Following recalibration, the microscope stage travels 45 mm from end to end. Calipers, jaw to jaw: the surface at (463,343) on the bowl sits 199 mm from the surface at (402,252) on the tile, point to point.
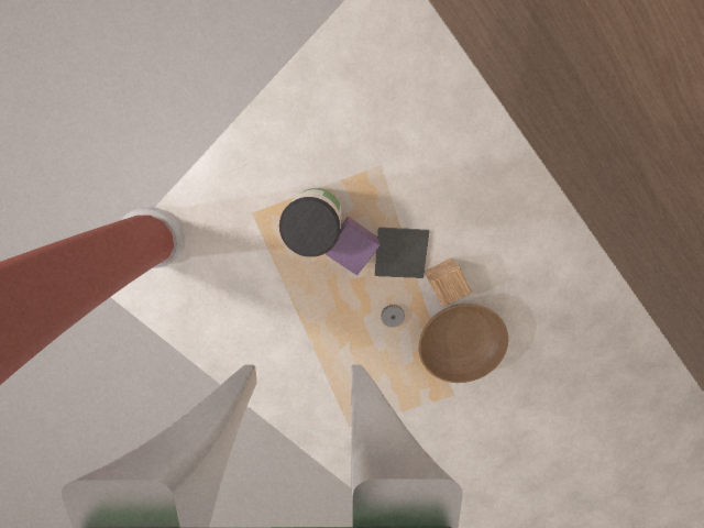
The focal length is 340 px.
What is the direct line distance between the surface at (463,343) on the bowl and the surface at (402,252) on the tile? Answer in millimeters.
199 mm, as you mentioned.
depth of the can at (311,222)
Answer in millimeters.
The camera is 406 mm from the can at (311,222).
